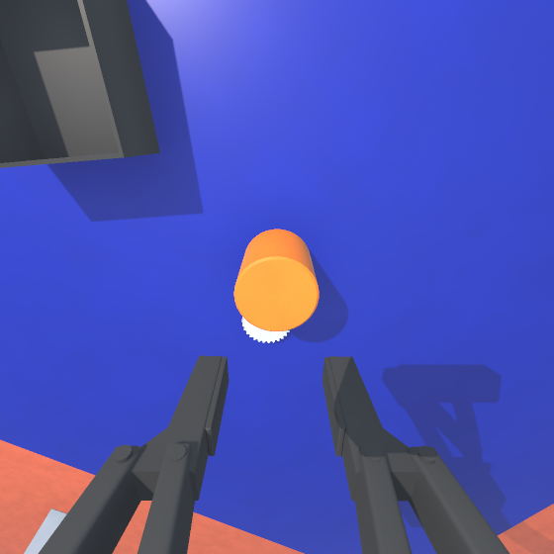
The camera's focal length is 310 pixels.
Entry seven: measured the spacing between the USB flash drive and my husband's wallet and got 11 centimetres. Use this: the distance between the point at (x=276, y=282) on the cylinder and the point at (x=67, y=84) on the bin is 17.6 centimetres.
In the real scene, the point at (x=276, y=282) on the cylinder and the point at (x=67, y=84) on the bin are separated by 17.6 centimetres, point to point.
